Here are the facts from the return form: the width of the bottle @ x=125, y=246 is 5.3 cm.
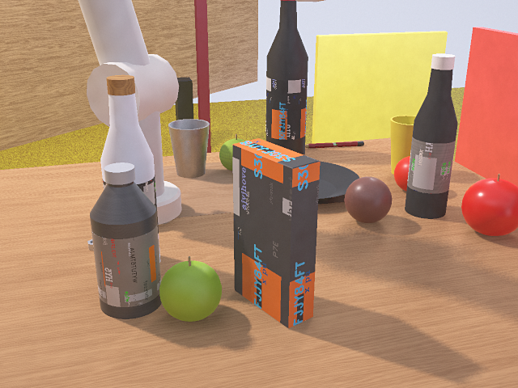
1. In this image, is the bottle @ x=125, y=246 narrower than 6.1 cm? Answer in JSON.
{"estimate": true}
